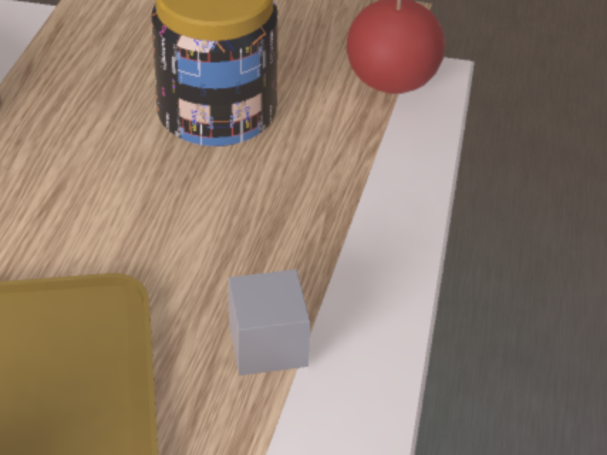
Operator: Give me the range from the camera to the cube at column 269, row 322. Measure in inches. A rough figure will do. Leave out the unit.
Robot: 29
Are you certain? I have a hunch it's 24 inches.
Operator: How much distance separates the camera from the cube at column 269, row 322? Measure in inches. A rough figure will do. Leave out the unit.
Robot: 29
